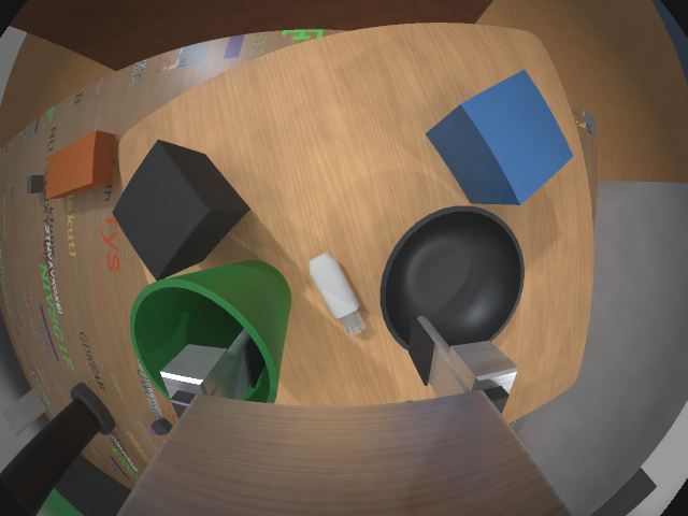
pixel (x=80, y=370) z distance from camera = 0.192 m
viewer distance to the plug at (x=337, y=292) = 0.148 m
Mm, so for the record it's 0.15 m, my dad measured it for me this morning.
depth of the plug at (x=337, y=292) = 0.15 m
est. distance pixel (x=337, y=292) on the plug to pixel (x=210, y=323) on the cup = 0.082 m
